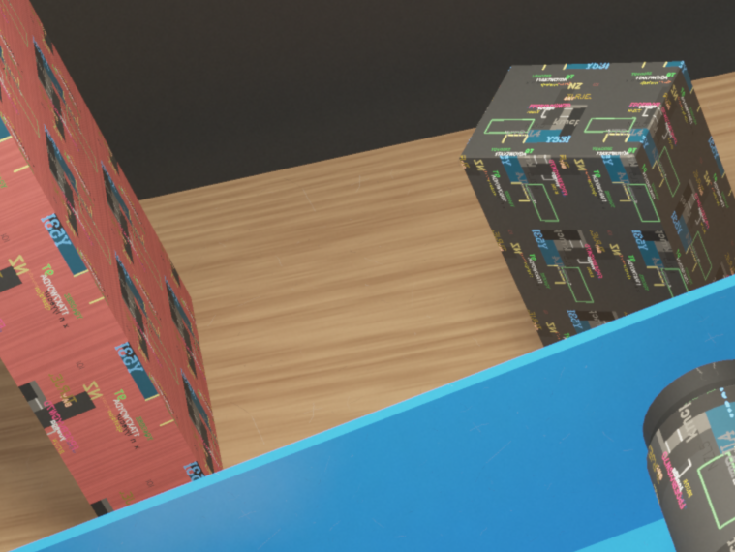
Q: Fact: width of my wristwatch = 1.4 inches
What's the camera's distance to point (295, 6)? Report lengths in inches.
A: 66.4 inches
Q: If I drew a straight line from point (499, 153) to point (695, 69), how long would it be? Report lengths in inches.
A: 14.2 inches
